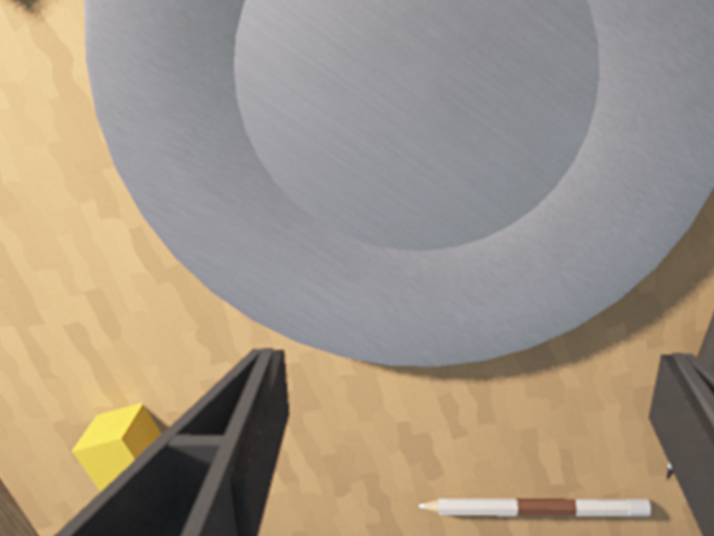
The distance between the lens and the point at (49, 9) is 0.284 m.
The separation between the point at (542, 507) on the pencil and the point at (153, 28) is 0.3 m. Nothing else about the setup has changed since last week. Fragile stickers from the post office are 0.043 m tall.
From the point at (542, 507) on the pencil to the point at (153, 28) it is 0.3 m.
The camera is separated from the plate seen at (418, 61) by 0.271 m.
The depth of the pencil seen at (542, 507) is 0.366 m.
